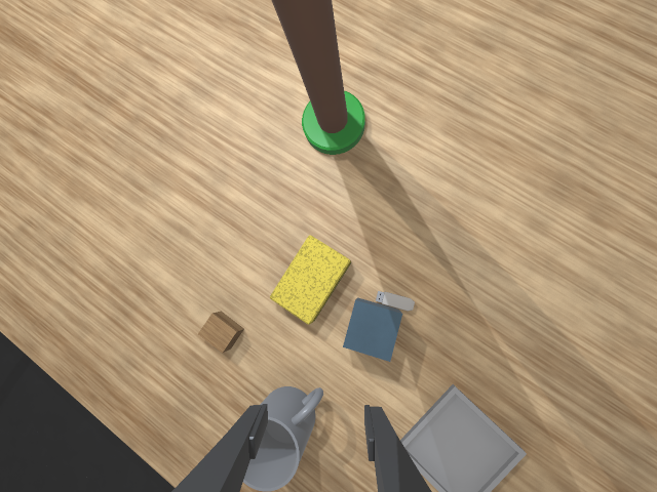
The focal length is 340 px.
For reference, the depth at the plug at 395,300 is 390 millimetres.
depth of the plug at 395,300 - 390 millimetres
